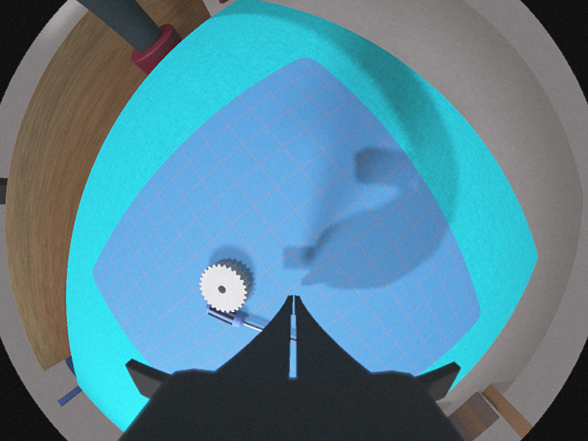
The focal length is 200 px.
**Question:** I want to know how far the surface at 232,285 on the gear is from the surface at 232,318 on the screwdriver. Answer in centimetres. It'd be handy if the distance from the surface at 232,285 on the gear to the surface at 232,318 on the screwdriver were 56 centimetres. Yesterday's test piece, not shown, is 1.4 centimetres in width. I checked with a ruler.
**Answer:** 3.7

